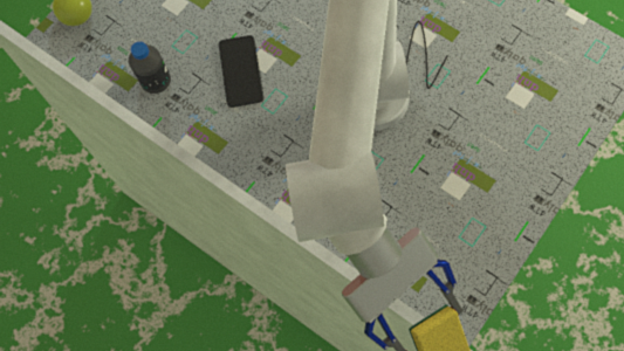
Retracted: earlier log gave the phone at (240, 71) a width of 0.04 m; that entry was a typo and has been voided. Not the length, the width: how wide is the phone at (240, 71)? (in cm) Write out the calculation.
Distance from the camera ≈ 164.3 cm
Endpoints: (223, 73), (259, 68)
Apparent span = sqrt((259 - 223)^2 + (73 - 68)^2) = 36 px
Focal length ≈ 850 px
Actual span = distance from the camera * apparent span / focal length = 164.3 * 36 / 850 = 7.0 cm
